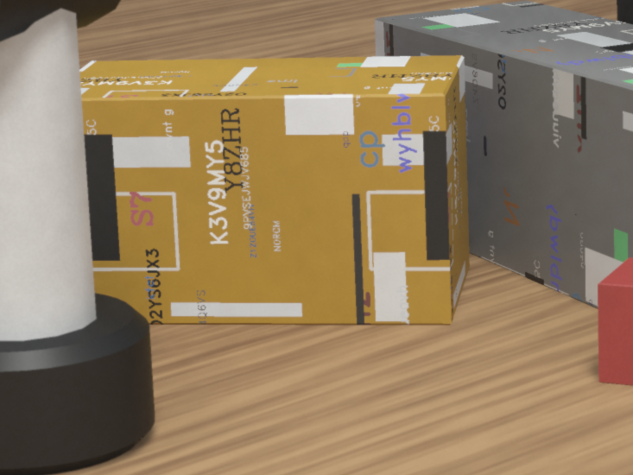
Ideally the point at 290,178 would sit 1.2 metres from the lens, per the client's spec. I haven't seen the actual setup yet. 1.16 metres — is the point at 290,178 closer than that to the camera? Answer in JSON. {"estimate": true}
